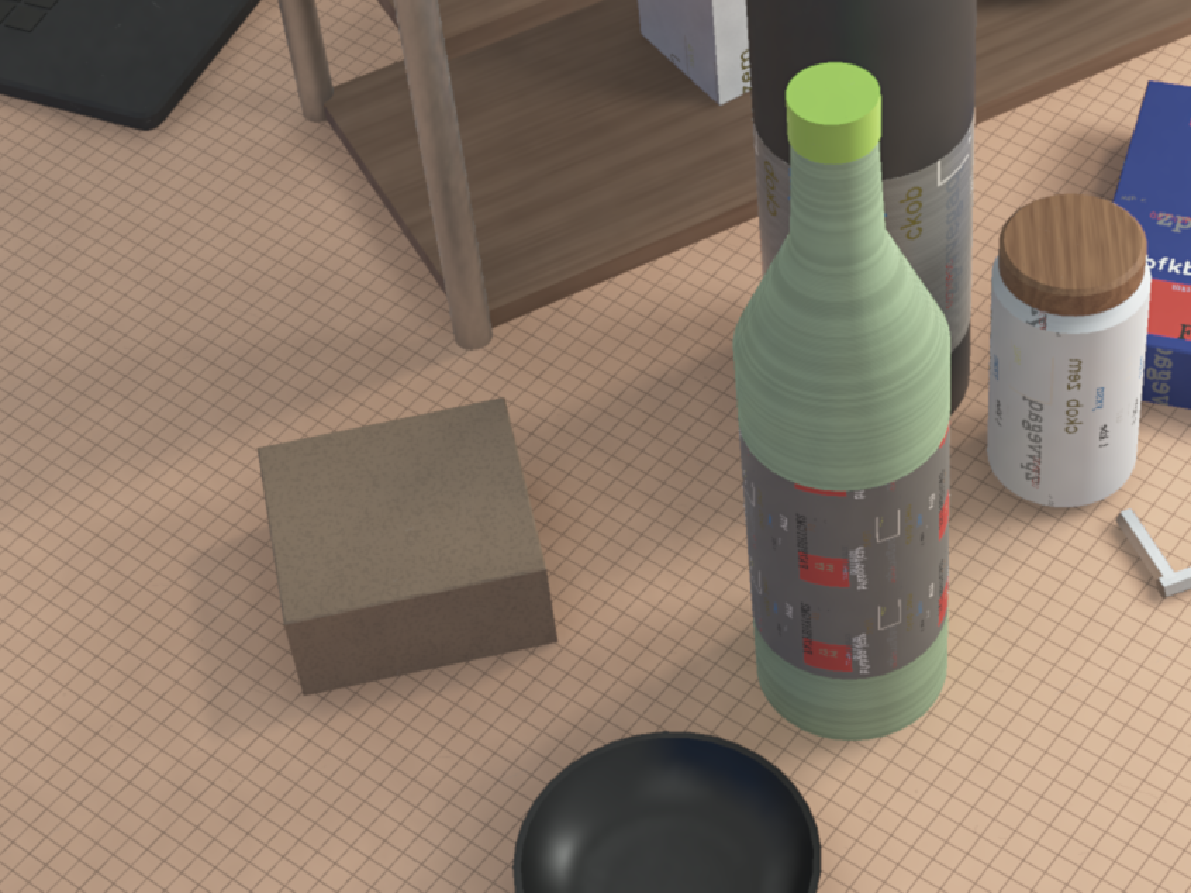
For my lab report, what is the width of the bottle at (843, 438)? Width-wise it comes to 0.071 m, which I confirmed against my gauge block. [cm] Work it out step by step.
True size = 7.1 cm, as given
Answer: 7.1 cm
